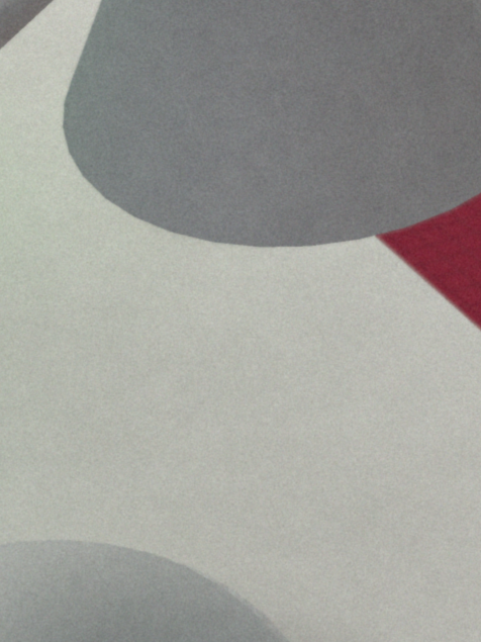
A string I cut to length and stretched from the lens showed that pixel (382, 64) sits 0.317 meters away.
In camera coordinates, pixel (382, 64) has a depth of 0.317 meters.
